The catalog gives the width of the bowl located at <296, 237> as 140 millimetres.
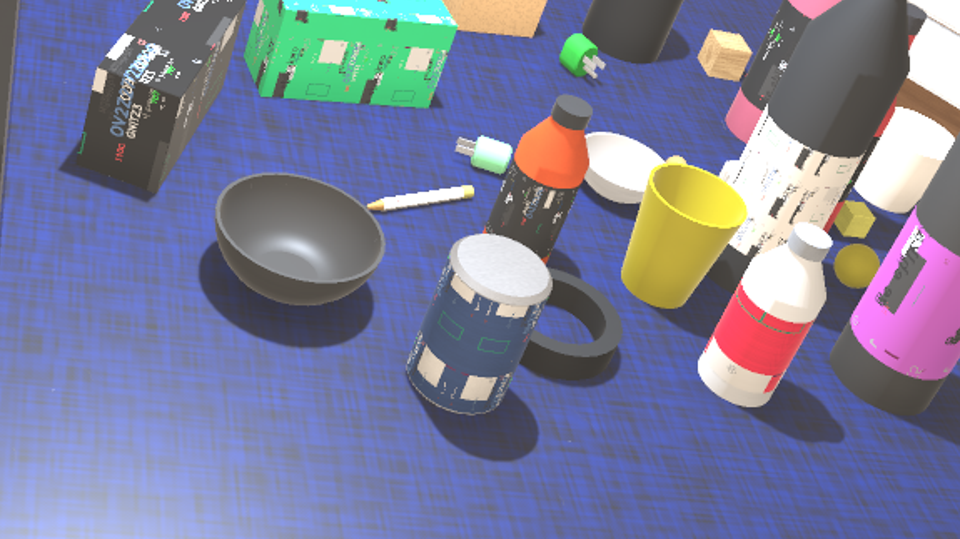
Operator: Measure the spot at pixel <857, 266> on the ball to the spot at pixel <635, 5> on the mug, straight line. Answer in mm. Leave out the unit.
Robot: 426
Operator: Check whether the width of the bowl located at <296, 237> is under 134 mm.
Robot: no
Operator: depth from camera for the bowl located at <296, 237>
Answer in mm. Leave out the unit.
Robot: 1322
